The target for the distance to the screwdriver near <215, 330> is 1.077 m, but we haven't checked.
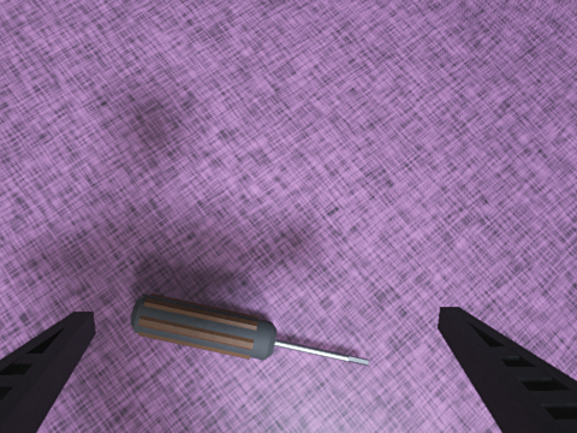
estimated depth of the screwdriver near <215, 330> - 0.209 m
